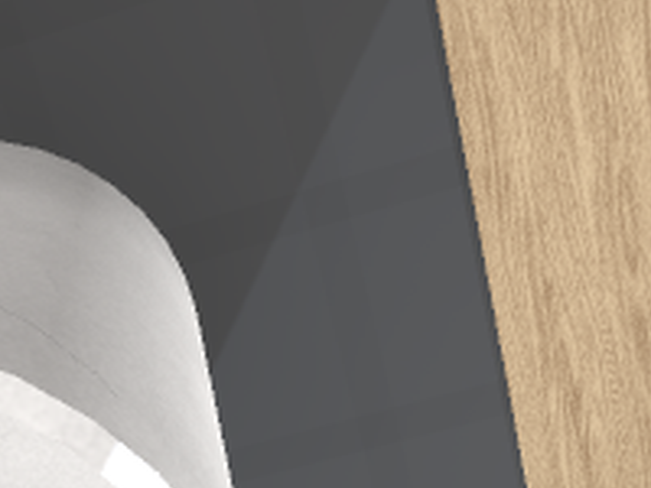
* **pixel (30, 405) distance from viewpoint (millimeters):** 69
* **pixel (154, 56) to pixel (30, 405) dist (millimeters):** 94
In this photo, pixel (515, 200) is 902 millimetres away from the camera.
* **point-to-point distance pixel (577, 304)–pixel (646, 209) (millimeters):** 94
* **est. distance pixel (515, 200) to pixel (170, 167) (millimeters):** 776
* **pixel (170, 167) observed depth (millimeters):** 146
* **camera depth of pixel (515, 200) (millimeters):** 902
